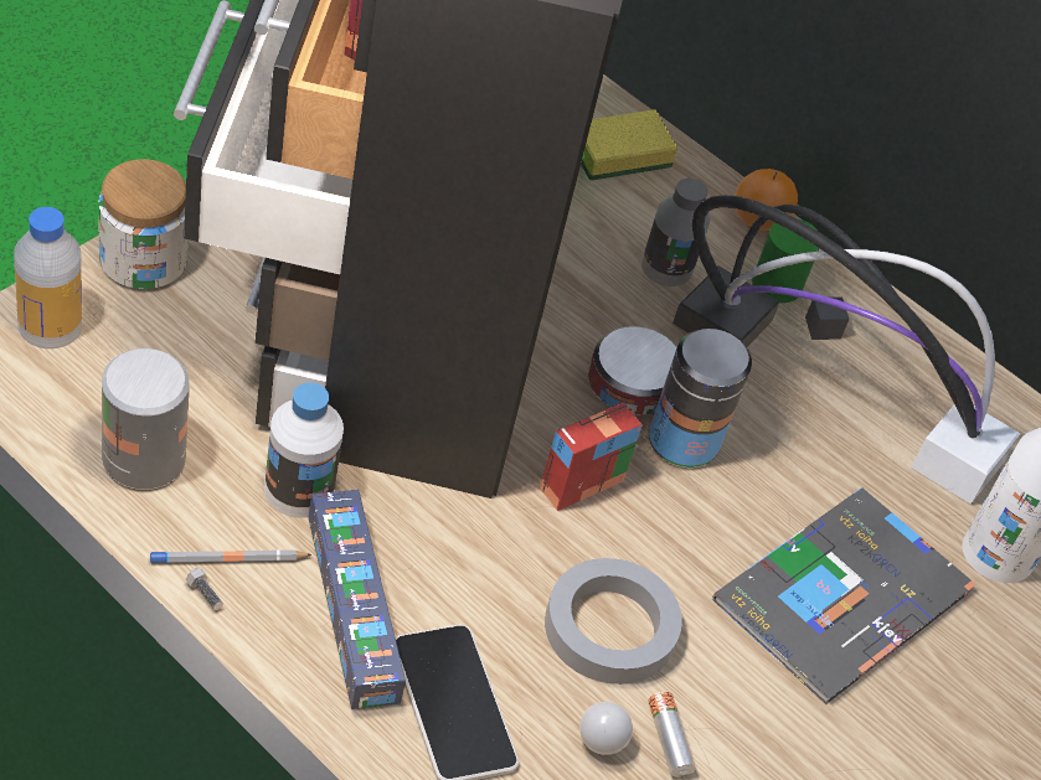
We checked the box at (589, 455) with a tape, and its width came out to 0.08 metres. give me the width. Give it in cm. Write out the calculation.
Actual span ≈ 8.0 cm (given)
So the width is 8.0 cm.
